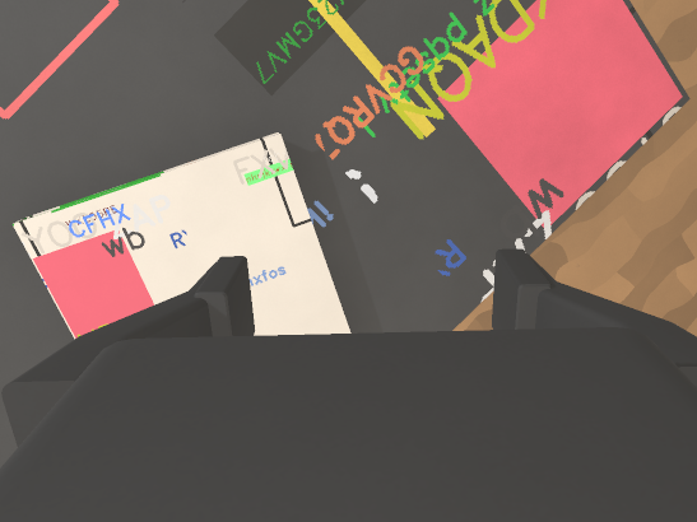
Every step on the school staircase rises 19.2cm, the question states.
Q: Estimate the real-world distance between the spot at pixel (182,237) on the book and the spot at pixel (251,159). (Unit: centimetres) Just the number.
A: 4.7
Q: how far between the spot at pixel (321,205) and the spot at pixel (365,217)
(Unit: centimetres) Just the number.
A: 2.3
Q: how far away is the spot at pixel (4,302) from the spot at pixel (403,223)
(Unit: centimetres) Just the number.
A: 19.3
